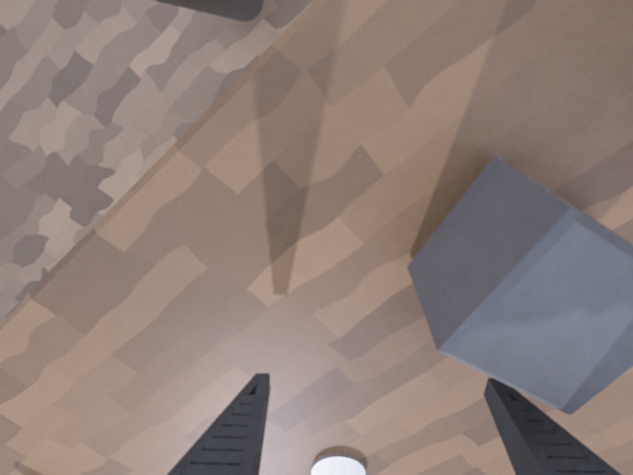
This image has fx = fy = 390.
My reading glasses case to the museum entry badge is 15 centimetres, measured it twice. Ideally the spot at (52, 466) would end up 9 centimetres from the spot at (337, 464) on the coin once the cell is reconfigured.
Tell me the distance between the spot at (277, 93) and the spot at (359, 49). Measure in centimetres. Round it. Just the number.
2
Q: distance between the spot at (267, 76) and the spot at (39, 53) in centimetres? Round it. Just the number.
112
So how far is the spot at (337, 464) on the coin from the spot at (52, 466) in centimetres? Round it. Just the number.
11
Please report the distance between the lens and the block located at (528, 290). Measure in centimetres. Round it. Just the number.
7
